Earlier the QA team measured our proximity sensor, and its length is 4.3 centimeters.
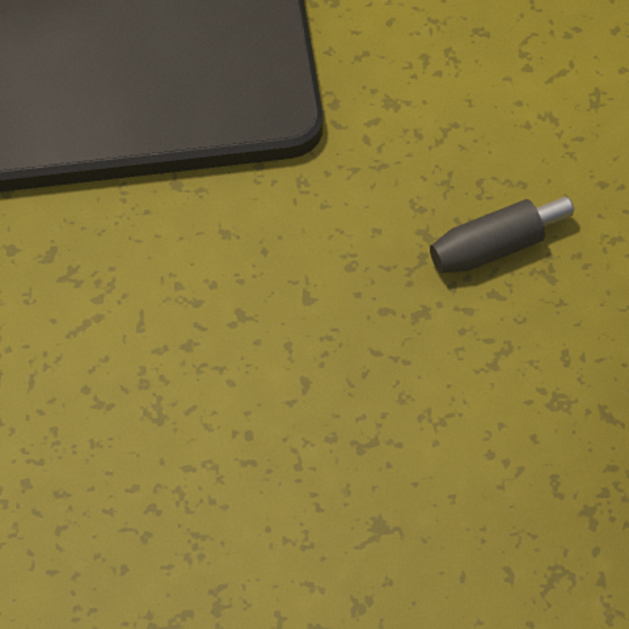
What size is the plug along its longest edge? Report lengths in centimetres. 4
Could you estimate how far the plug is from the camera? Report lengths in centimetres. 59.7
